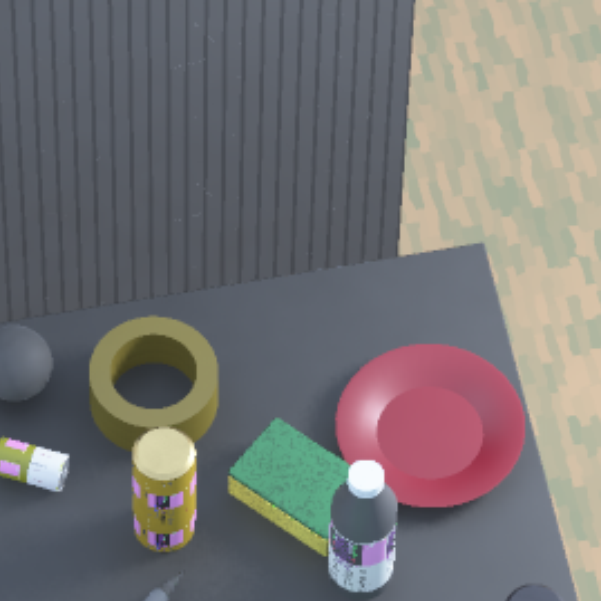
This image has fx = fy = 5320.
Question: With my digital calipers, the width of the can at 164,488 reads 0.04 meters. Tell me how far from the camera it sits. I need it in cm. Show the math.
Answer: Physical size ≈ 4.0 cm (from the question)
Edges: (135, 489), (193, 489)
Size in the image = 193 - 135 = 58 px
Depth = focal length * physical size / size in the image = 5320 * 4.0 / 58 = 366.9 cm
